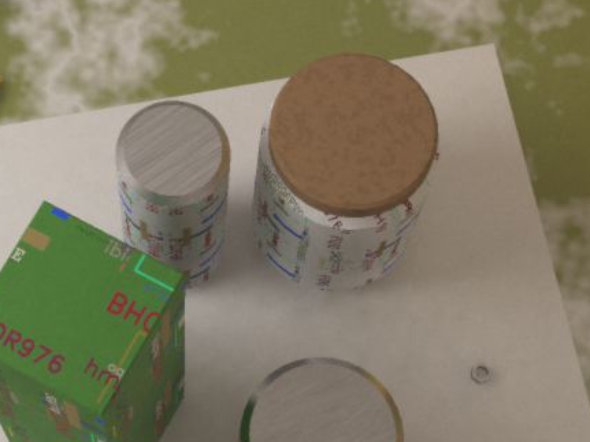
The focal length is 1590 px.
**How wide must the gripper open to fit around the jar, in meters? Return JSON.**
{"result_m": 0.083}

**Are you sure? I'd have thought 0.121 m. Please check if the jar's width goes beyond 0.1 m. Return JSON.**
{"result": false}

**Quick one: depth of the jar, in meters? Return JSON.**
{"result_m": 0.738}

